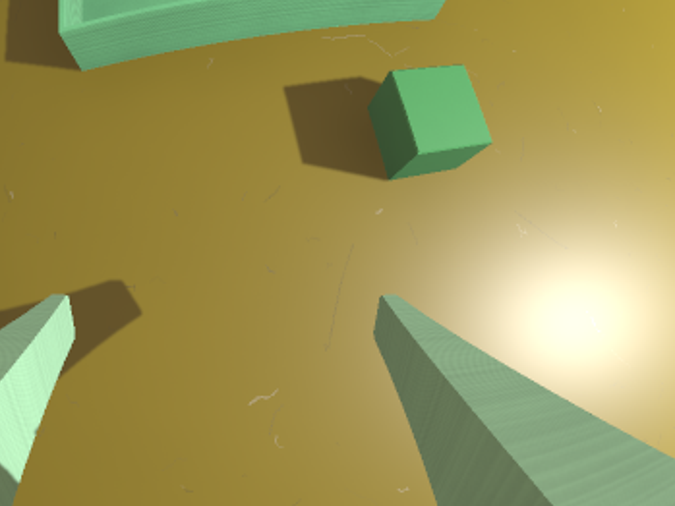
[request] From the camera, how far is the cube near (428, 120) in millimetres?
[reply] I'd estimate 172 mm.
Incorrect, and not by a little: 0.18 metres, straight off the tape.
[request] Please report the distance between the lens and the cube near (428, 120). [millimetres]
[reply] That's given as 180 mm.
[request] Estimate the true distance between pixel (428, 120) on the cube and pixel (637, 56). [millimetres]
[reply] I get 240 mm.
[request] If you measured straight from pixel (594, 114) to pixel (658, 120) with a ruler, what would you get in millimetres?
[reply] Straight line: 76 mm.
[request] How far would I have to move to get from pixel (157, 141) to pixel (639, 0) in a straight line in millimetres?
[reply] Straight line: 404 mm.
